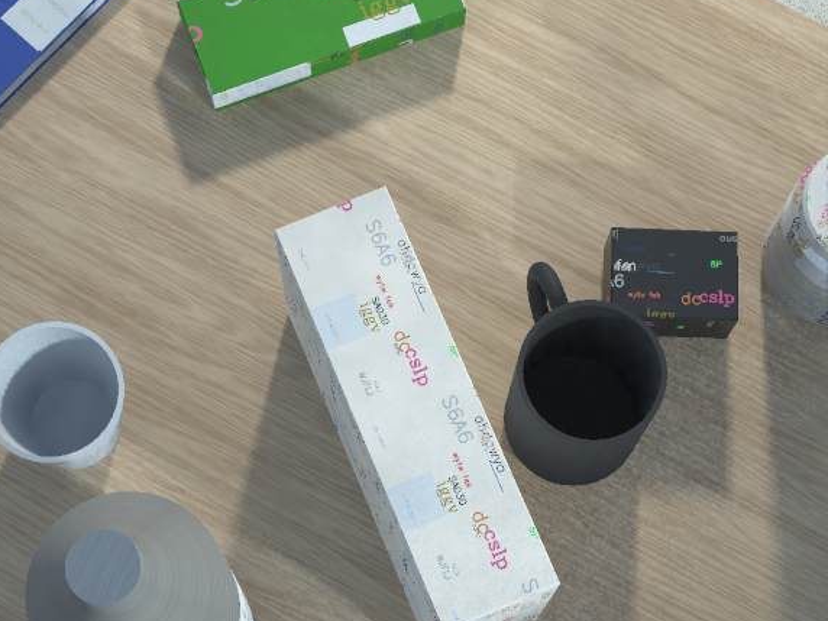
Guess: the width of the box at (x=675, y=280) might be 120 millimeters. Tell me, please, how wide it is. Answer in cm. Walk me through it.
Depth ≈ 111.5 cm
Edges: (604, 280), (737, 285)
Size in pixels = sqrt((737 - 604)^2 + (285 - 280)^2) = 133 px
Focal length ≈ 2040 px
Actual size = depth * size in pixels / focal length = 111.5 * 133 / 2040 = 7.3 cm
